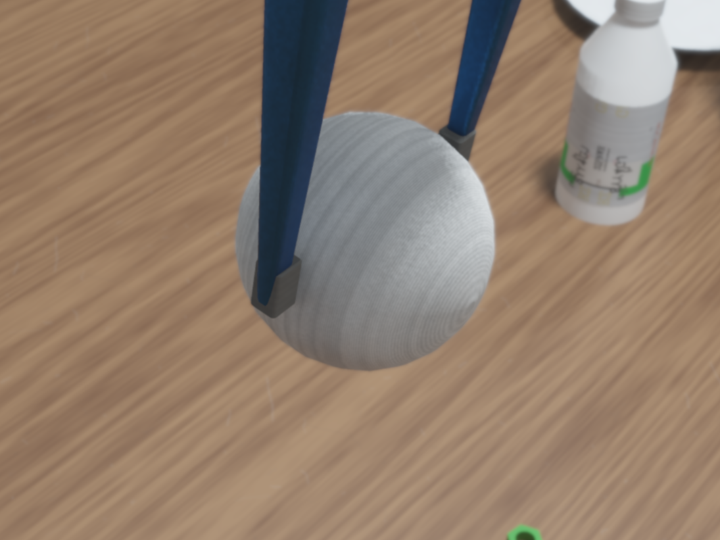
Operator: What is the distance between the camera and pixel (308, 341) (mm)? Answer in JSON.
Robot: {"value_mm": 312}
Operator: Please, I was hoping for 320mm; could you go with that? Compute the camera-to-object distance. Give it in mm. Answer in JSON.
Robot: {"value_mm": 312}
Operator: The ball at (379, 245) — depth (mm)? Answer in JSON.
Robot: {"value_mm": 296}
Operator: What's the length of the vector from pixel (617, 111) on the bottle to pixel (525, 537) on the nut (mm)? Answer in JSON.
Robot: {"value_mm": 278}
